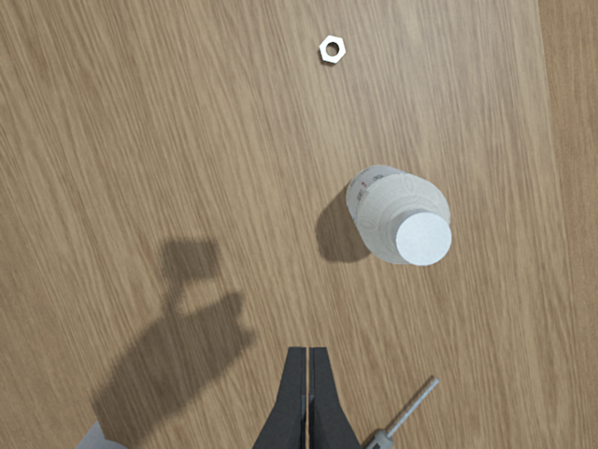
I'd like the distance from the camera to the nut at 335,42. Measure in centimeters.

34

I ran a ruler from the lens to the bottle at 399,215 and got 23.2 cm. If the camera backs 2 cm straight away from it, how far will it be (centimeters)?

25.2

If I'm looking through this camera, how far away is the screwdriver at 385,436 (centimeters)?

40.9

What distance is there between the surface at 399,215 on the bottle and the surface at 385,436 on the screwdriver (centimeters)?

28.7

